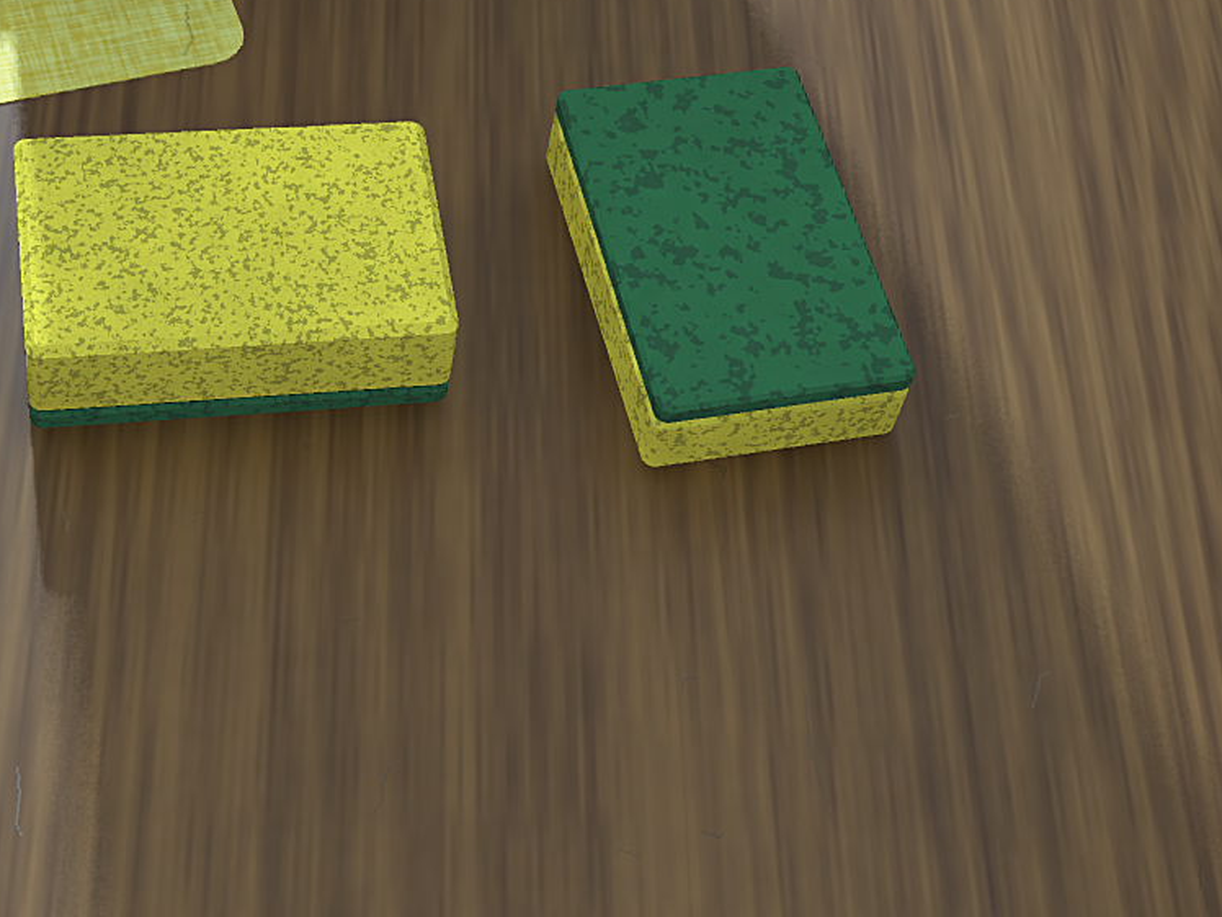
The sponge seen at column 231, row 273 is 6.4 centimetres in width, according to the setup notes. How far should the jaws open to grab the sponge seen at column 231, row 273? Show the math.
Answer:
Real size ≈ 6.4 cm, as given
There's nothing to calculate: the width is 6.4 cm.
